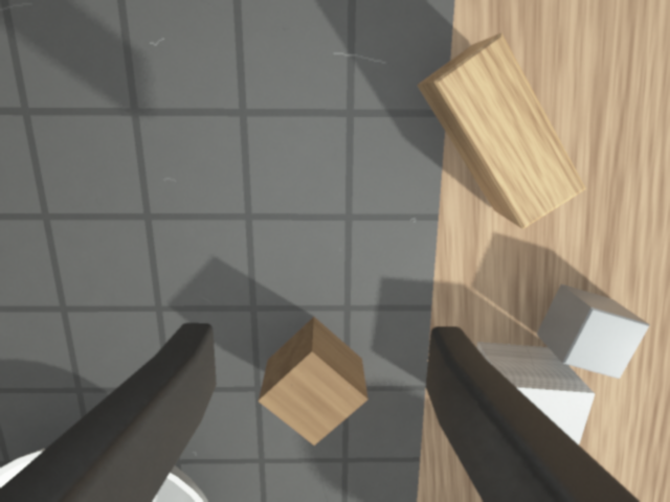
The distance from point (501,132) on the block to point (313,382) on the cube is 12.1cm.
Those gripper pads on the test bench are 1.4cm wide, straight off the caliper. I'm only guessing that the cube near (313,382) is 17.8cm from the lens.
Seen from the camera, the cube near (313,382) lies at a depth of 19.2cm.
